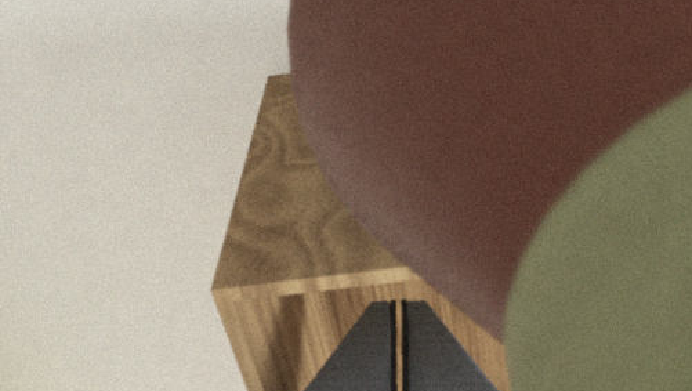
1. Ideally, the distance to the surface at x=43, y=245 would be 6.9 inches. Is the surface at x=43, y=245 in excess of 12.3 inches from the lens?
No.
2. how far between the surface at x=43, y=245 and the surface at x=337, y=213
Approximately 4.1 inches.
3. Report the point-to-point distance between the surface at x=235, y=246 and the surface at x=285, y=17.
Approximately 2.4 inches.
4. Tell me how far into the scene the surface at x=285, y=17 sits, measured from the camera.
Approximately 6.4 inches.
